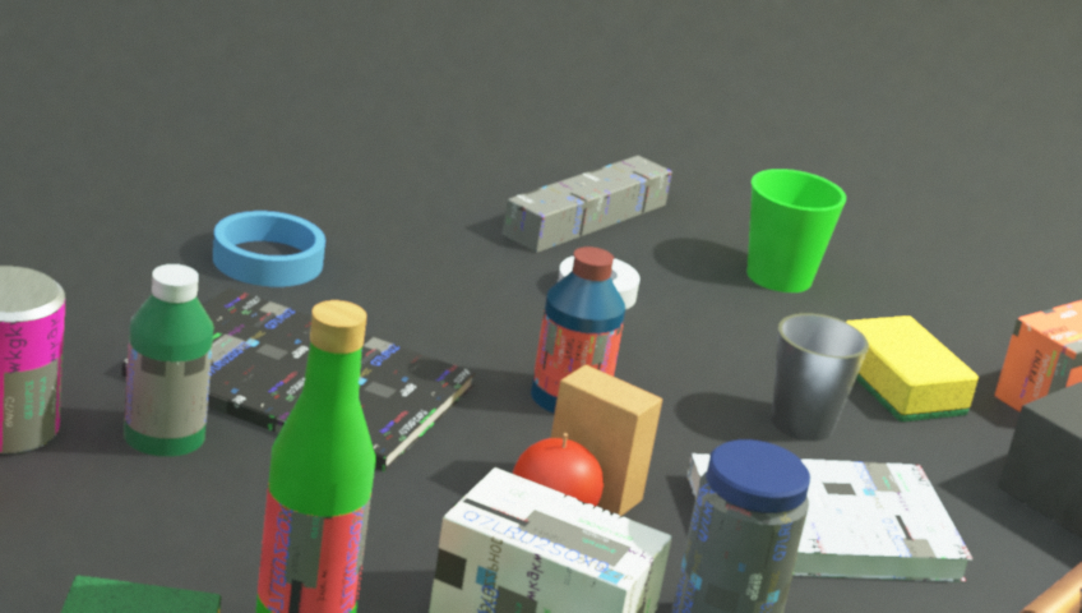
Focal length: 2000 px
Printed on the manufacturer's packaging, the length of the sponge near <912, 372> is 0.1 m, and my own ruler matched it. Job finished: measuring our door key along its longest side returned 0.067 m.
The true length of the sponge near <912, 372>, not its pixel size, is 0.1 m.
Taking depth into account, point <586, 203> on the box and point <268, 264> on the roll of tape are 0.3 m apart.
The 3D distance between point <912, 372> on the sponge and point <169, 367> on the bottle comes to 0.5 m.
